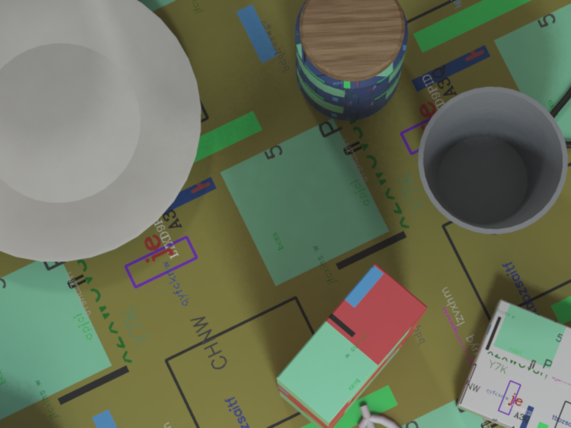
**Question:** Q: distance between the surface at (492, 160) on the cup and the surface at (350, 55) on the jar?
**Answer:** 0.16 meters.

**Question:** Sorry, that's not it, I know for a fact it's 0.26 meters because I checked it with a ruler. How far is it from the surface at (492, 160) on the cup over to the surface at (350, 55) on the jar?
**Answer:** 0.26 meters.

